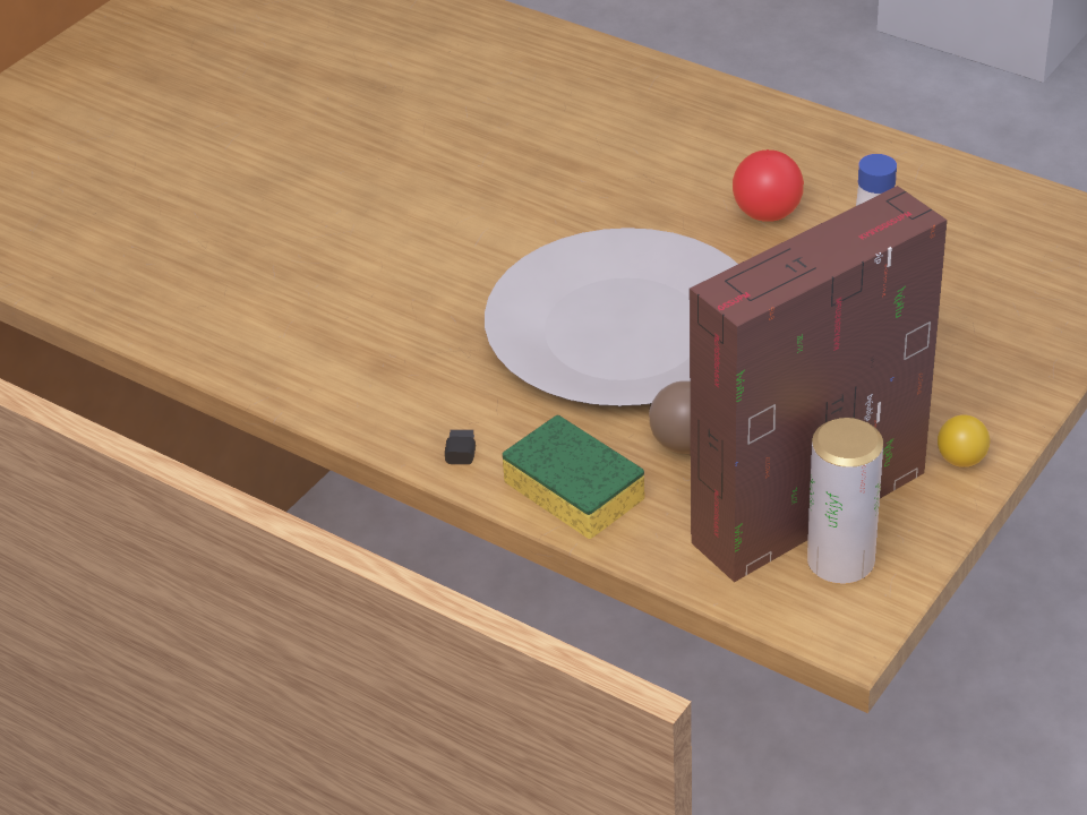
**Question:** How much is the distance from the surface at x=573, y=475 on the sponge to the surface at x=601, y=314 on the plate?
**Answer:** 0.24 metres

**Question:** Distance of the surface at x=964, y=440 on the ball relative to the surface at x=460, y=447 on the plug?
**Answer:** 0.41 metres

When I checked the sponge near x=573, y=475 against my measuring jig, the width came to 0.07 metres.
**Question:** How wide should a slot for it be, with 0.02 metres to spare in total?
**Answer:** 0.09 metres

